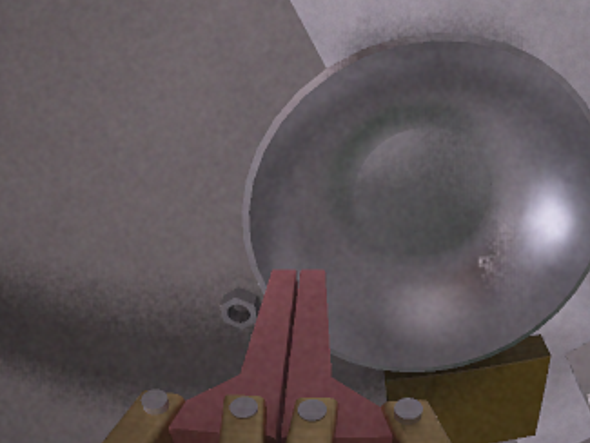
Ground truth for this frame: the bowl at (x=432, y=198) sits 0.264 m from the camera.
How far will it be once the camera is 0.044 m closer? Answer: 0.22 m.
